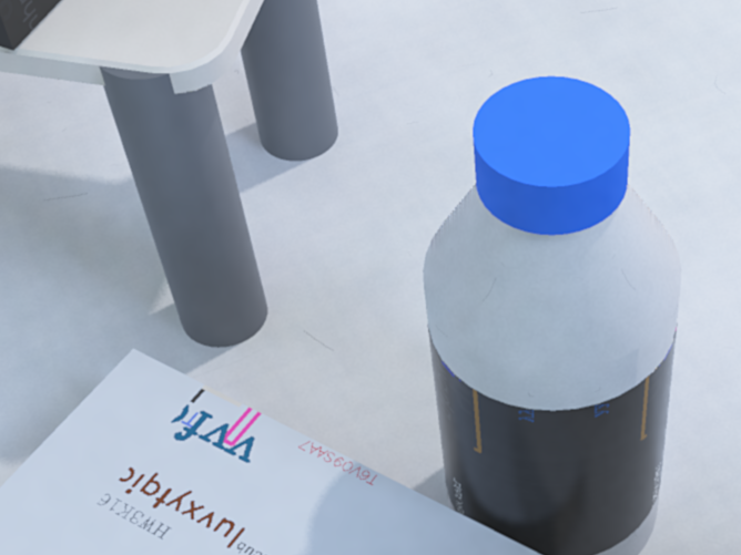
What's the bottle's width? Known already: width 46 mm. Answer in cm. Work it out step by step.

True size ≈ 4.6 cm (given)
No estimate is needed, so the answer is 4.6 cm.
